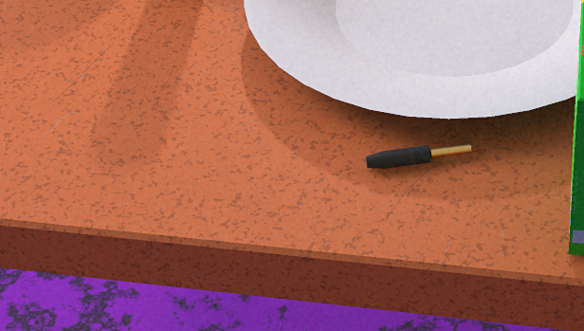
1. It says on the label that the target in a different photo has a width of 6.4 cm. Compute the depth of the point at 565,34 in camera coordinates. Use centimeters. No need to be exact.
67
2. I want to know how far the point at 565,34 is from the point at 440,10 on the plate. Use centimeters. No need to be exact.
6
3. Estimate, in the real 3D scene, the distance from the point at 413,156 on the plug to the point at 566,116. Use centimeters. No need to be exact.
7
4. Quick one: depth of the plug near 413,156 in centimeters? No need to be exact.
62
